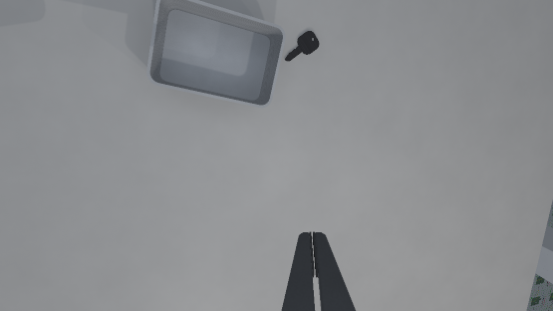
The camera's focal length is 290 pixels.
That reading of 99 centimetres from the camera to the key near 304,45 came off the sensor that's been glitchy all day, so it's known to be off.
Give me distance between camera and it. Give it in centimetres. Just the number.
35.4

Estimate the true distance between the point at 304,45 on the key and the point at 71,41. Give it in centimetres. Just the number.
24.9

